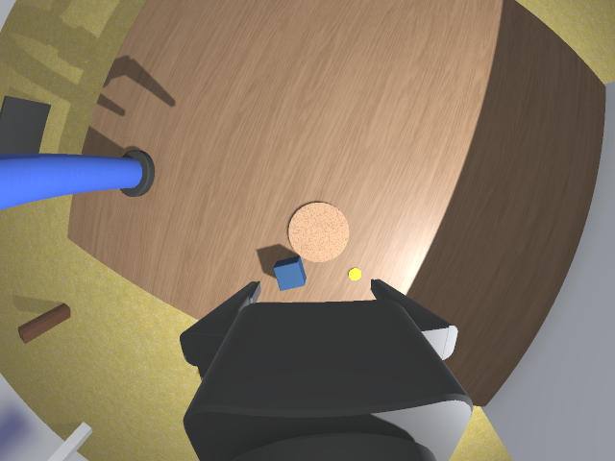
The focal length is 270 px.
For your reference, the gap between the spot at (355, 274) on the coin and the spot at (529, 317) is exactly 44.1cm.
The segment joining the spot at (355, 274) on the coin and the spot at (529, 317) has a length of 44.1cm.
